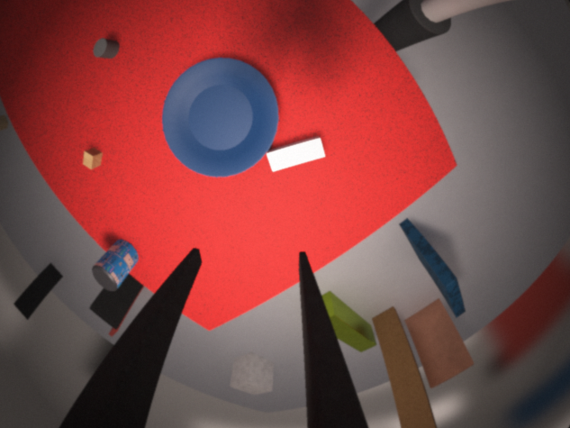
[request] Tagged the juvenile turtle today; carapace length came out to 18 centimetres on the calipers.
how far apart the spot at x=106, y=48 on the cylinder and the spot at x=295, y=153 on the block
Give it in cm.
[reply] Looks like 38.7 centimetres.
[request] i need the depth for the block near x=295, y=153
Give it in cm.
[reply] Around 32.1 centimetres.
